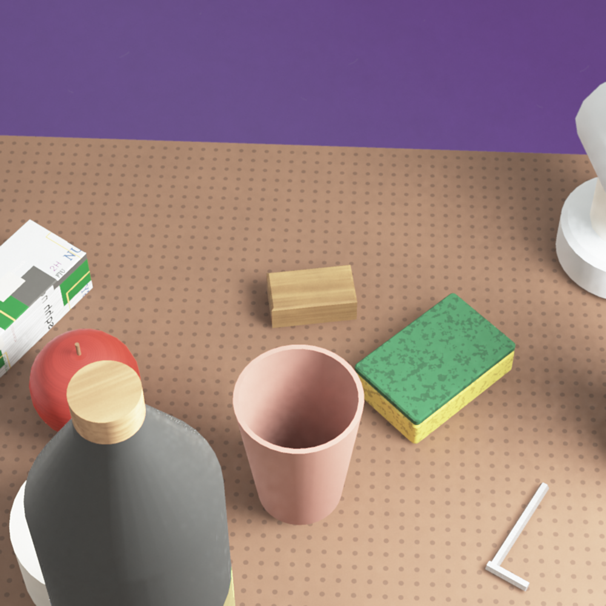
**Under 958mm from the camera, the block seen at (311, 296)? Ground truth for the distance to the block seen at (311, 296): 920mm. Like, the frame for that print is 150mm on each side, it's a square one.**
yes

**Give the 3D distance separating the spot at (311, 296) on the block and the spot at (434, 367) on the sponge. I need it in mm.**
90mm

